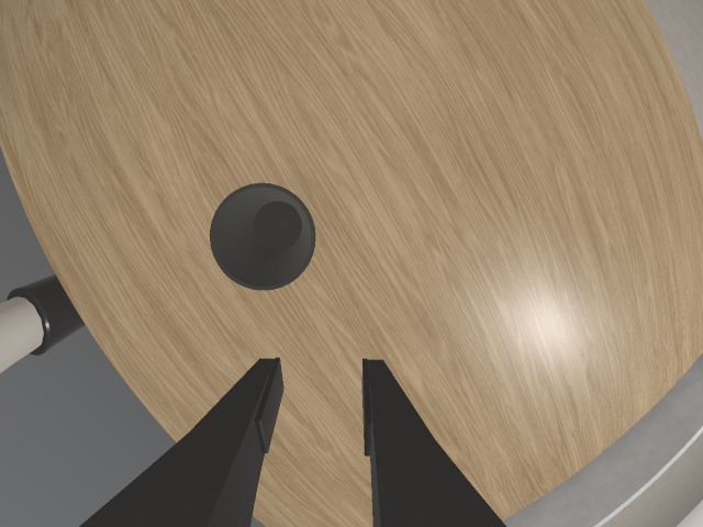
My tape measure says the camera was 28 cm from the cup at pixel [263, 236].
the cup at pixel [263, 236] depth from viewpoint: 28 cm.
